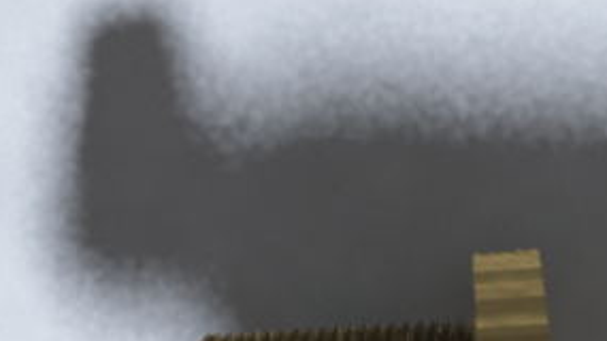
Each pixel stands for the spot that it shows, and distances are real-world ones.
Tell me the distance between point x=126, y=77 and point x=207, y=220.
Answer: 2.6 cm
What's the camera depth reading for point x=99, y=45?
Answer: 16.4 cm
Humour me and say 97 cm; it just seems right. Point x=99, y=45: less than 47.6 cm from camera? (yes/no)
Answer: Yes
